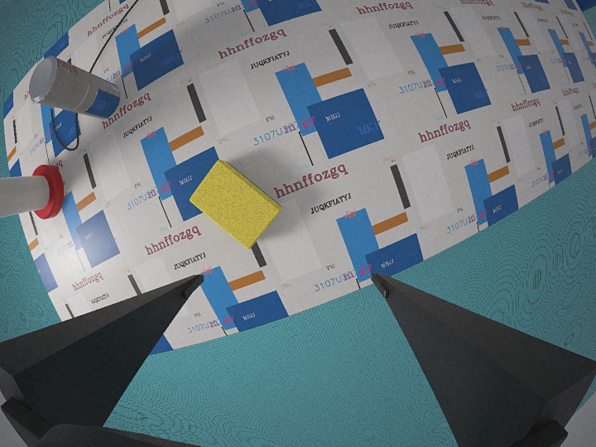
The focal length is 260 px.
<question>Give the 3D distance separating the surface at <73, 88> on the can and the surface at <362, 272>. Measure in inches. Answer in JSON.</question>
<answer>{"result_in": 16.2}</answer>
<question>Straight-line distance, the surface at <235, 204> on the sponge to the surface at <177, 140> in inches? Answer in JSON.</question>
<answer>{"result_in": 4.7}</answer>
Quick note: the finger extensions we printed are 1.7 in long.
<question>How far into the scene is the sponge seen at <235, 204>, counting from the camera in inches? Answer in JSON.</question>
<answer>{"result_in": 10.8}</answer>
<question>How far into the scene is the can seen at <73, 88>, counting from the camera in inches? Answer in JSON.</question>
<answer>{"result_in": 7.3}</answer>
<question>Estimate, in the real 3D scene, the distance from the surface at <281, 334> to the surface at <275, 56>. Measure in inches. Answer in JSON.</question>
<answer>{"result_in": 40.8}</answer>
